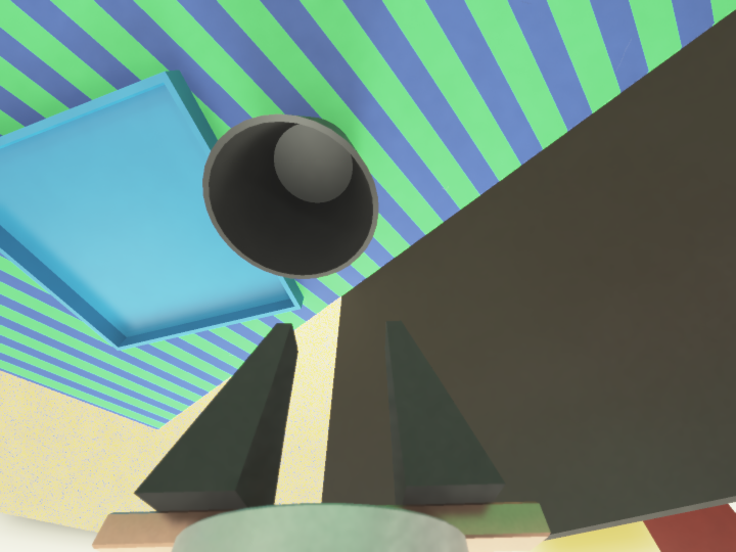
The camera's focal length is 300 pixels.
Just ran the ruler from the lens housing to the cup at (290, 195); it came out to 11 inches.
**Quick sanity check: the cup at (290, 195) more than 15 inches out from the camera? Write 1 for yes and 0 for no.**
0

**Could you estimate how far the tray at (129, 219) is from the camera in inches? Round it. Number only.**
12

